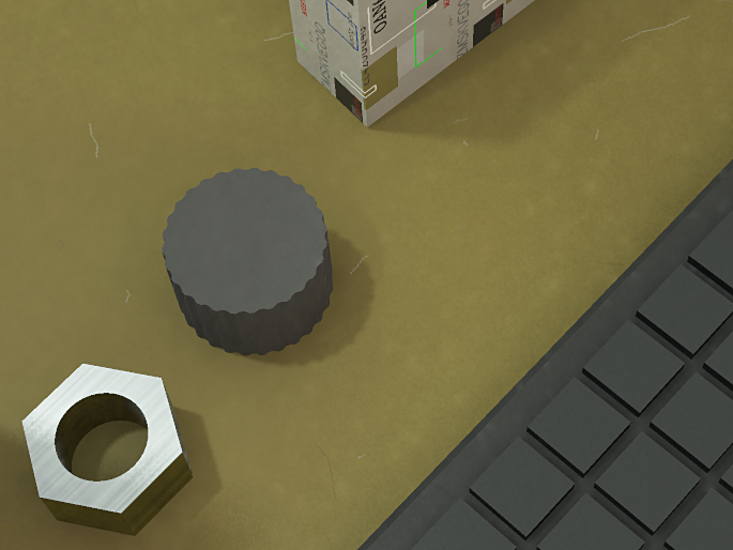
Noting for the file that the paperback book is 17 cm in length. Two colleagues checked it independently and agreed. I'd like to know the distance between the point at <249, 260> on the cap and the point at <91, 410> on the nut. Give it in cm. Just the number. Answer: 5
